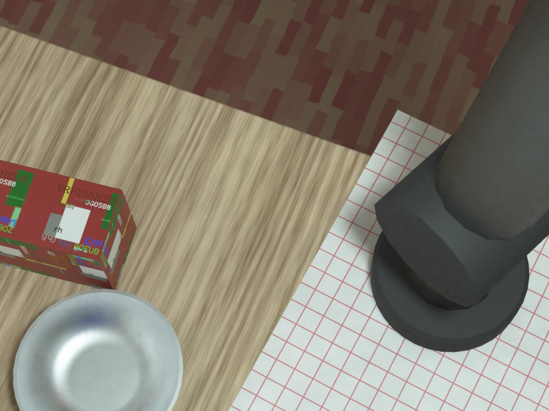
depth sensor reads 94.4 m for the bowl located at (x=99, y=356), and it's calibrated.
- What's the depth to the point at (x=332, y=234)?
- 98.4 cm
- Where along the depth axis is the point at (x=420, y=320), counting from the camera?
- 91.8 cm
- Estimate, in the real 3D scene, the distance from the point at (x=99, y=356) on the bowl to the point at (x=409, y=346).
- 26.3 cm
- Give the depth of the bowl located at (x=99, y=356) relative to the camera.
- I think there's been a mix-up: it looks like 94.4 cm, not 94.4 m.
